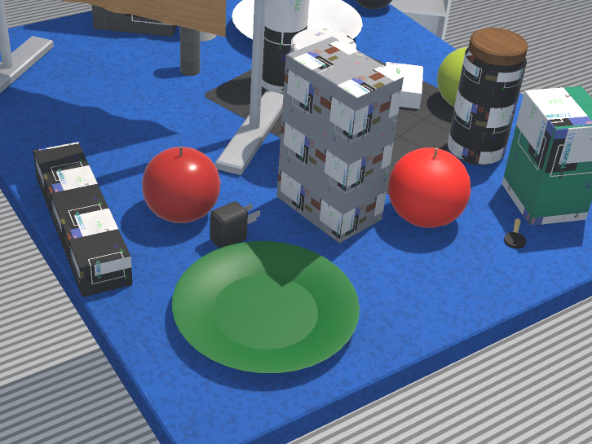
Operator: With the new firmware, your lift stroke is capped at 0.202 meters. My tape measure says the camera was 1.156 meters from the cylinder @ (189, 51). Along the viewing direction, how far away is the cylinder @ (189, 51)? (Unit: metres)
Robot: 1.156
